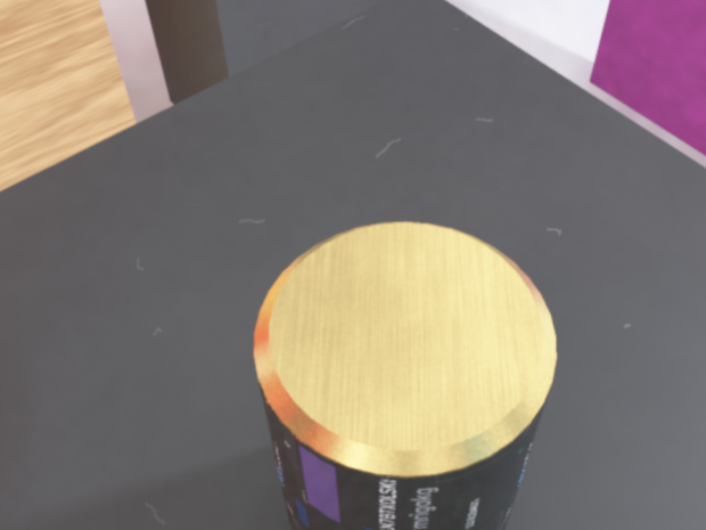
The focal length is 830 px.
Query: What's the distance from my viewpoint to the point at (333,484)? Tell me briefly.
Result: The depth is 0.194 m.
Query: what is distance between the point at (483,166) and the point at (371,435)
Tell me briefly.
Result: Roughly 0.23 m in a straight line.
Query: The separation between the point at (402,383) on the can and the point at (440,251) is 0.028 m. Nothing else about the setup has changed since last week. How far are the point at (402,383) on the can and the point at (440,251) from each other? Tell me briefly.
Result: Using the given value, 0.028 m.
